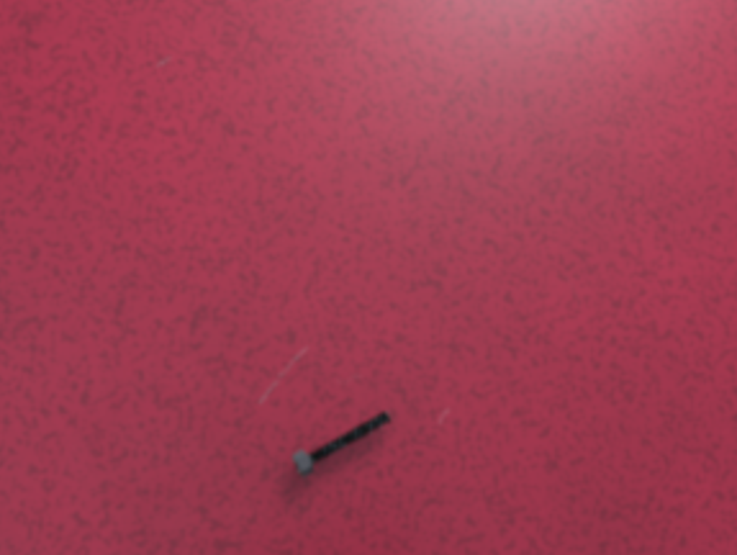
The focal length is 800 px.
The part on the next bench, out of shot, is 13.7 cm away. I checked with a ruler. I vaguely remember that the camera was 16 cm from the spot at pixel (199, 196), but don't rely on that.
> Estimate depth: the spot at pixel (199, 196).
18.4 cm
